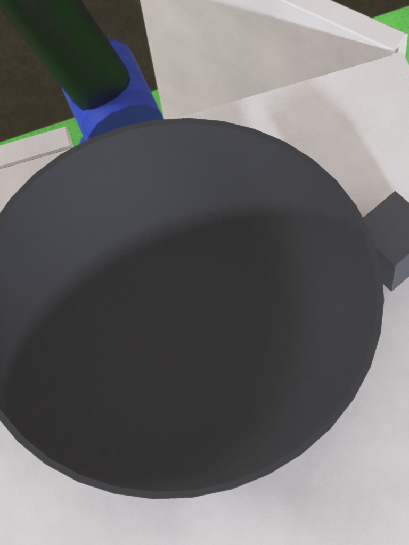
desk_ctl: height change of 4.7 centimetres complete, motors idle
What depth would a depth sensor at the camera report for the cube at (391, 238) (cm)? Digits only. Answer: 52.4
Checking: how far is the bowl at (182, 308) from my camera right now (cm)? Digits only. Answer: 54.4
